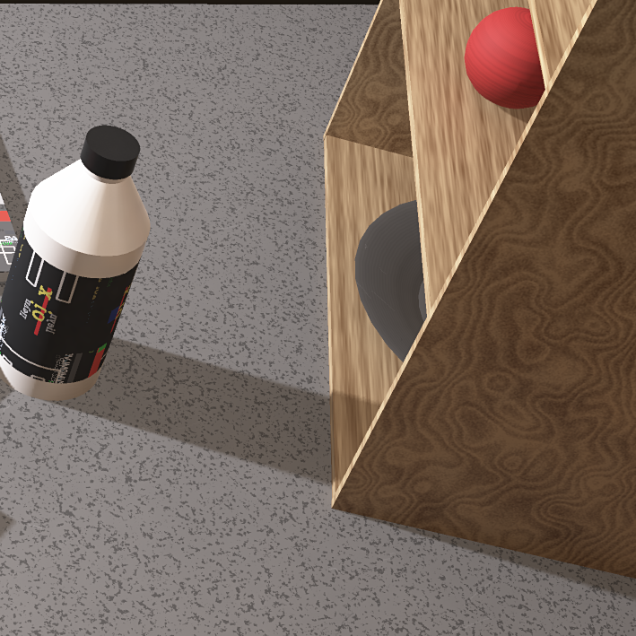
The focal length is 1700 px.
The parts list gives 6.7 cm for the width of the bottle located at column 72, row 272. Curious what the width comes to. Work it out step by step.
Physical size ≈ 6.7 cm, as given
There's nothing to calculate: the width is 6.7 cm.
